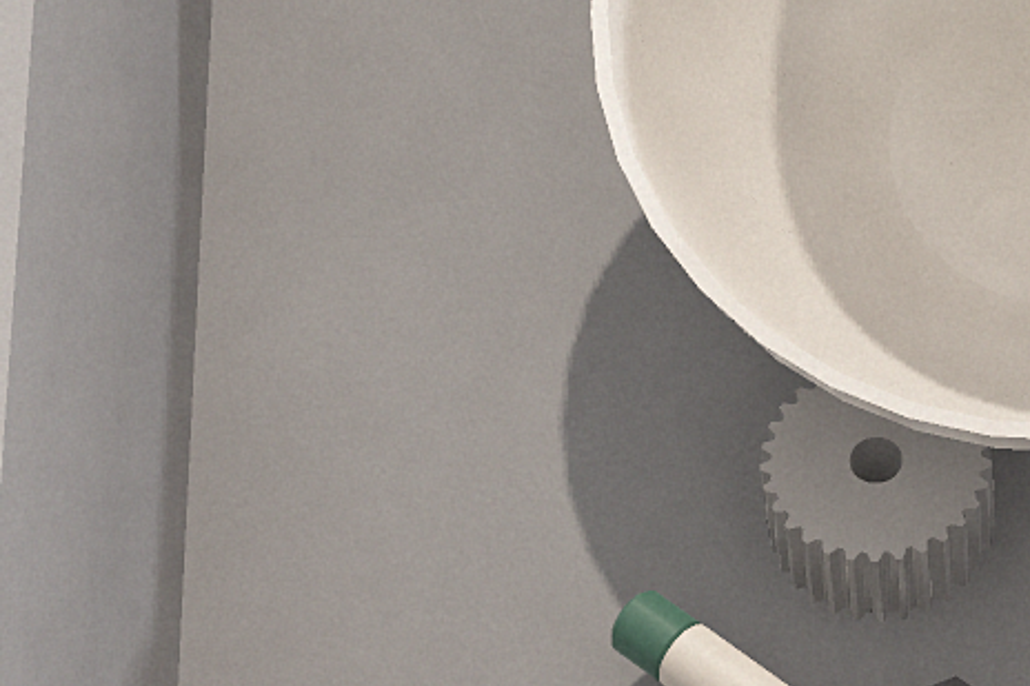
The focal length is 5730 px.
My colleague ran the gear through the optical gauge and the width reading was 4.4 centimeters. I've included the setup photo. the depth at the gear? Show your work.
Actual size ≈ 4.4 cm (given)
Edge pixels: (762, 476), (982, 555)
Size in the image = √((982 − 762)² + (555 − 476)²) = 234 px
Distance from the camera = focal length × actual size ÷ size in the image = 5730 × 4.4 ÷ 234 = 107.7 cm
